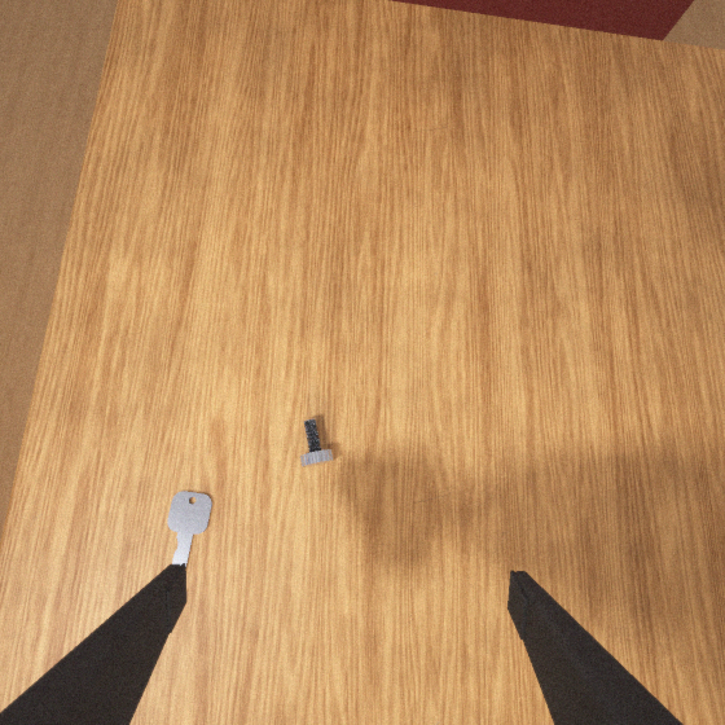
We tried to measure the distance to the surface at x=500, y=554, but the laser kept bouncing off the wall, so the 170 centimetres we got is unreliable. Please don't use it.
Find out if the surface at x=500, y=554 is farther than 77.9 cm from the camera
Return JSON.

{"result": false}

